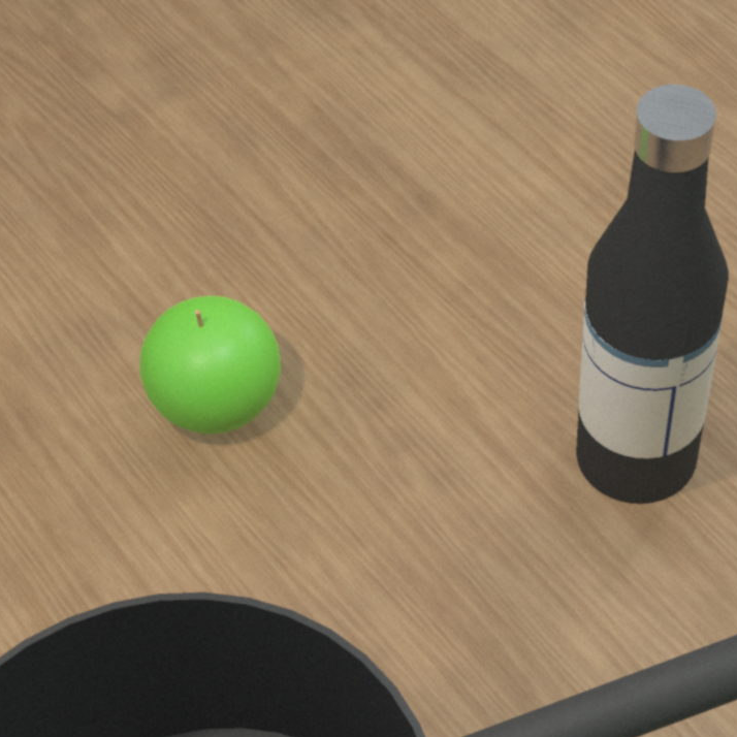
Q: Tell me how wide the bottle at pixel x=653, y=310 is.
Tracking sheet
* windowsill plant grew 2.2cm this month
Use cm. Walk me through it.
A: Depth ≈ 67.4 cm
Endpoints: (586, 289), (724, 298)
Size in pixels = √((724 − 586)² + (298 − 289)²) = 138 px
Focal length ≈ 1620 px
Physical size = depth × size in pixels / focal length = 67.4 × 138 / 1620 = 5.7 cm
